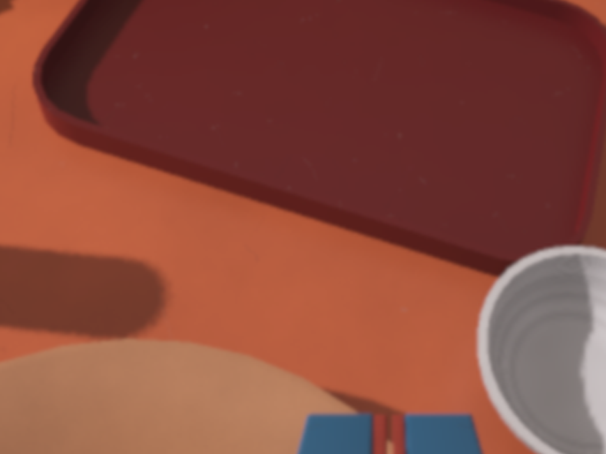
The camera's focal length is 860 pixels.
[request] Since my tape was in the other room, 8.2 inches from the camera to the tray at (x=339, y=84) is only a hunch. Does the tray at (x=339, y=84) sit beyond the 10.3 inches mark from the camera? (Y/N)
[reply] Y.
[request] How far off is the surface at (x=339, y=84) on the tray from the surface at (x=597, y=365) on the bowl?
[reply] 6.1 inches.
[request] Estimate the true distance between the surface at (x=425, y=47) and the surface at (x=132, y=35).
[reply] 5.1 inches.
